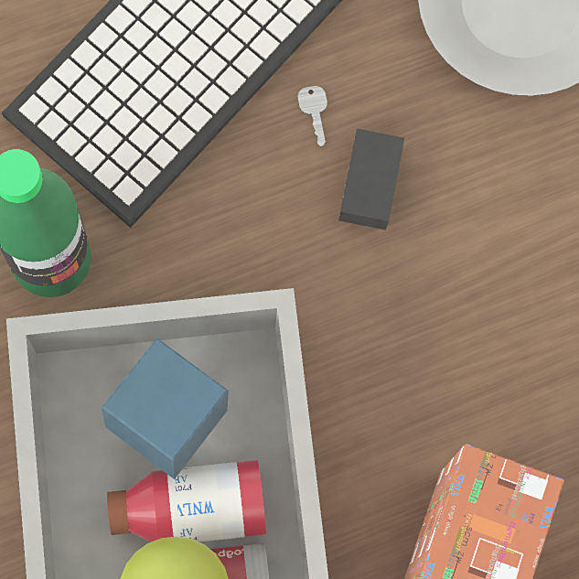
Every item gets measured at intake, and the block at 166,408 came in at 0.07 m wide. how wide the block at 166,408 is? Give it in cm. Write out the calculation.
Real size ≈ 7.0 cm (your figure)
No estimate is needed, so the answer is 7.0 cm.
